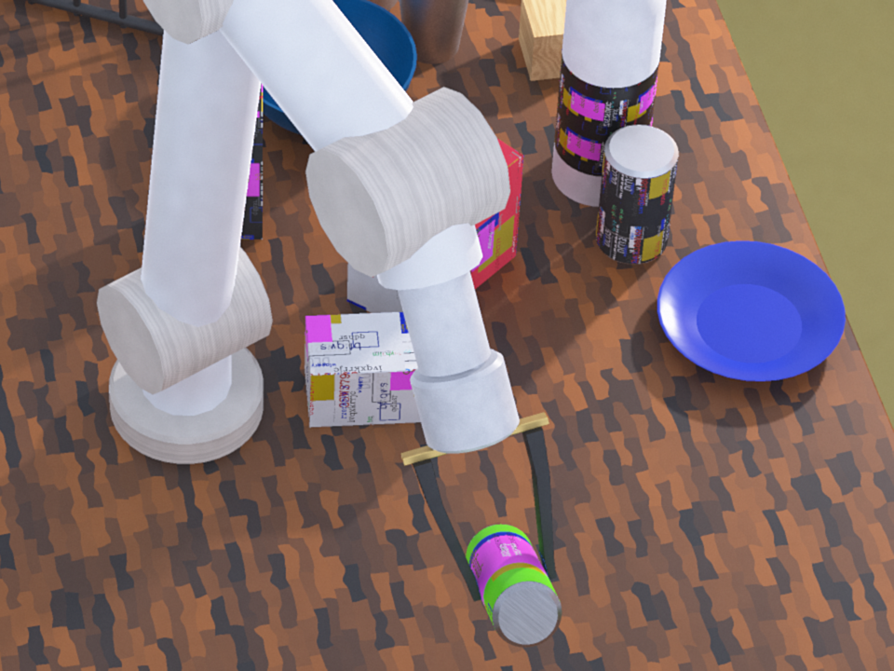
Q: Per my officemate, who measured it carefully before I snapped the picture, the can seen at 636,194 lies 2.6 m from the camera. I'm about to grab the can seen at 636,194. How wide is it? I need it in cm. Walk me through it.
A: Distance = 260.0 cm (your figure)
Endpoints: (600, 190), (673, 198)
Size in pixels = √((673 − 600)² + (198 − 190)²) = 73 px
Focal length ≈ 3620 px
True size = distance × size in pixels ÷ focal length = 260.0 × 73 ÷ 3620 = 5.2 cm
